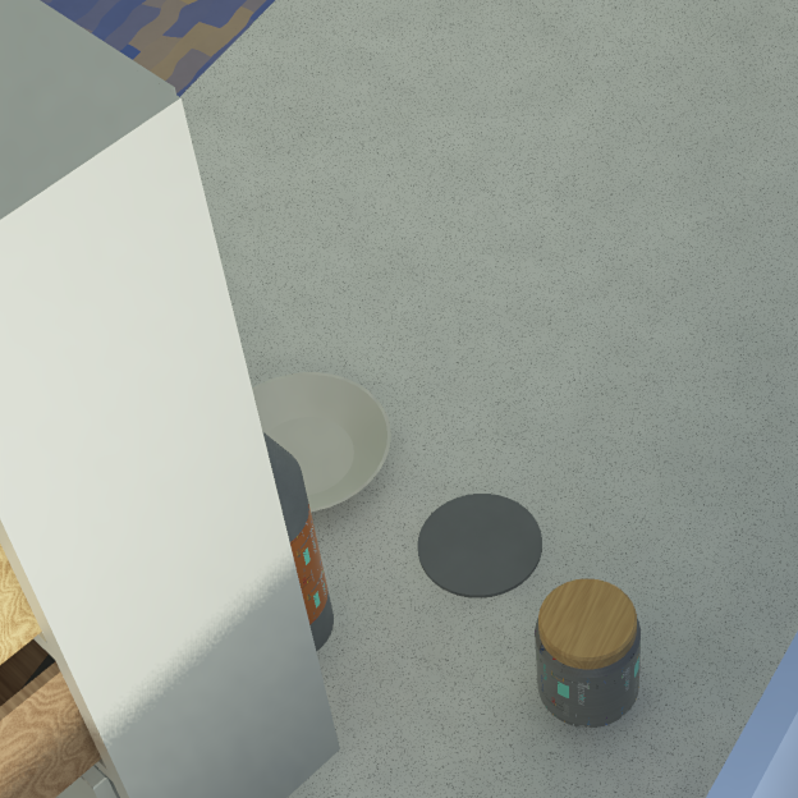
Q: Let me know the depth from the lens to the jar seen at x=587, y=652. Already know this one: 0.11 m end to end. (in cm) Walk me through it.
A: Physical size = 11.0 cm (given)
Edge pixels: (587, 578), (587, 727)
Apparent size = 727 - 578 = 149 px
Focal length ≈ 1720 px
Depth = focal length × physical size / apparent size = 1720 × 11.0 / 149 = 127.0 cm
